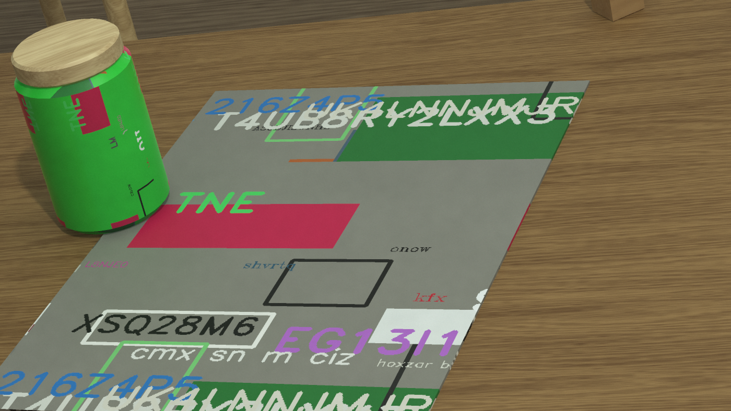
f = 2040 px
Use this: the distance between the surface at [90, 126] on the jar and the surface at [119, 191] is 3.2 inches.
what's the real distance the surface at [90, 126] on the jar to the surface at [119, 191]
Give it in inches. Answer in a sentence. It comes to 3.2 inches.
